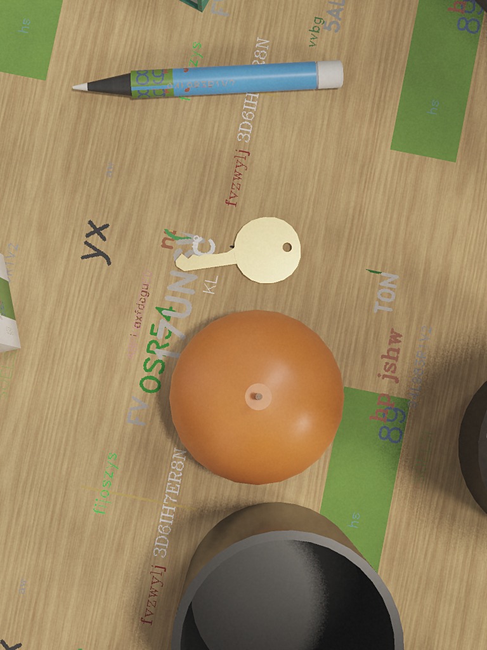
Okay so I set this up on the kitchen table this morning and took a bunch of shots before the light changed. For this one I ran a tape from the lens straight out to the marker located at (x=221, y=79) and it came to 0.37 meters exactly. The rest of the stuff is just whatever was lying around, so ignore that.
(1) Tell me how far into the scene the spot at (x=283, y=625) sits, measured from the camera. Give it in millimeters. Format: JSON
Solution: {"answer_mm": 365}
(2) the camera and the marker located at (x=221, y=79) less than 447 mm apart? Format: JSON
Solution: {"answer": true}
